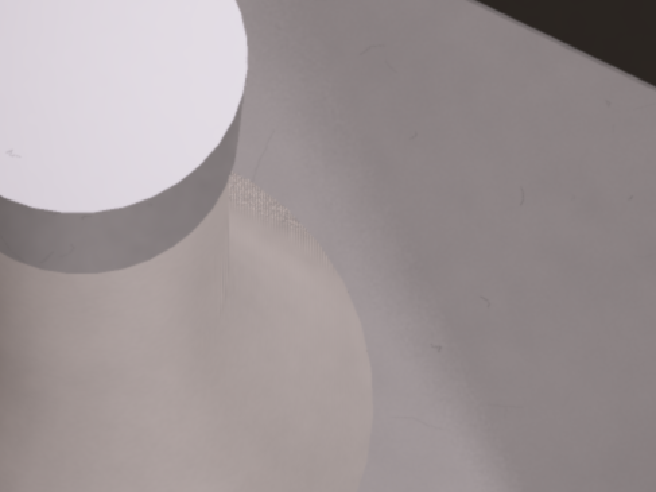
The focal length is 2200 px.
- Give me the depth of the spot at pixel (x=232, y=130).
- roughly 19.6 centimetres
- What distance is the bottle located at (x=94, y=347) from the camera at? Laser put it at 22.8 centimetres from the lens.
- 22.8 centimetres
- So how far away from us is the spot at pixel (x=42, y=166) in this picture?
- roughly 19 centimetres
